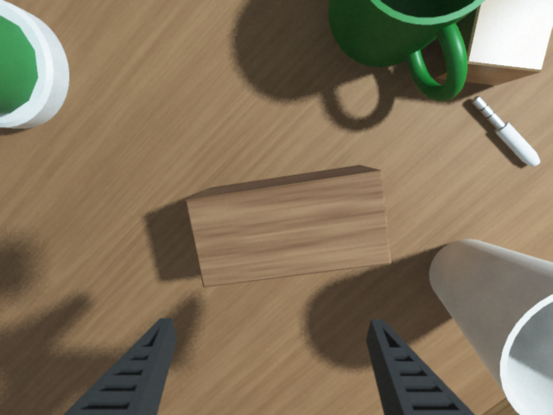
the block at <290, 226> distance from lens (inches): 7.8
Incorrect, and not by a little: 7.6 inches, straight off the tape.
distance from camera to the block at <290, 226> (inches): 7.6
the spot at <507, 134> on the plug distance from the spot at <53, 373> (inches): 16.9
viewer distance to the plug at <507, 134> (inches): 9.1
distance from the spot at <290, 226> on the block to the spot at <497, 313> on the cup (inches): 4.6
